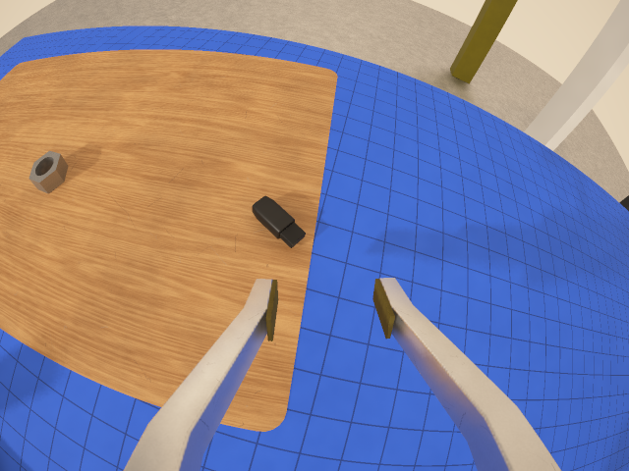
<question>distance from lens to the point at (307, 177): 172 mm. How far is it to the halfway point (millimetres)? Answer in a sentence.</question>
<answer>It works out to 86 mm.</answer>
